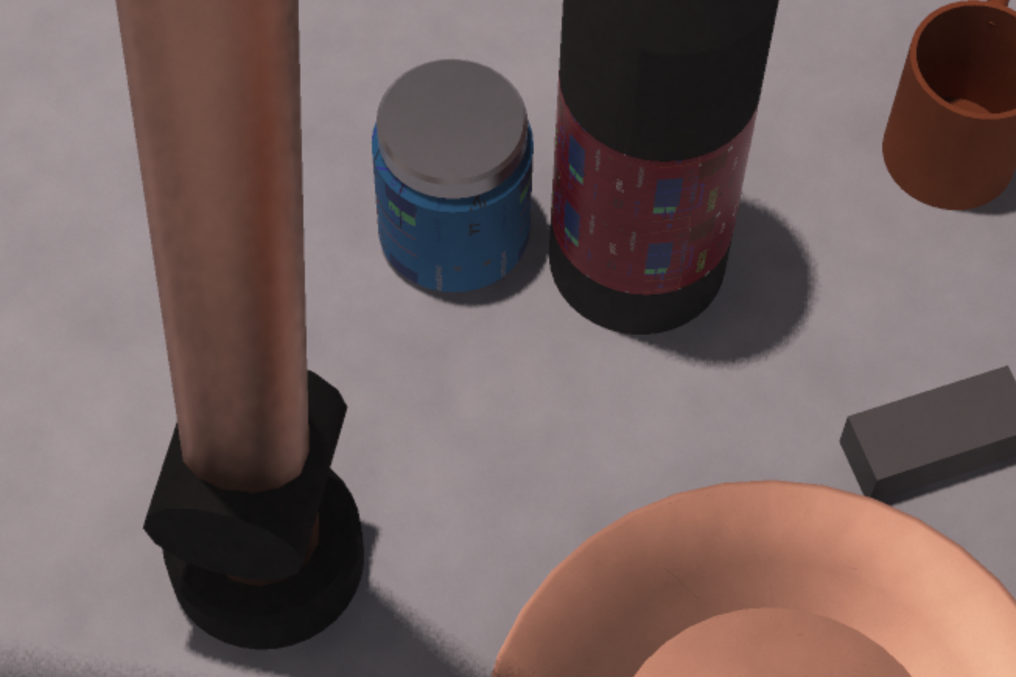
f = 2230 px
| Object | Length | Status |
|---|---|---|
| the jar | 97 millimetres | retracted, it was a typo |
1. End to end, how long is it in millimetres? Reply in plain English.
Along its longest axis, the jar measures 114 millimetres.
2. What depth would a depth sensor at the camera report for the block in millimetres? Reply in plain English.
Relative to the camera, the block sits at a depth of 1039 millimetres.
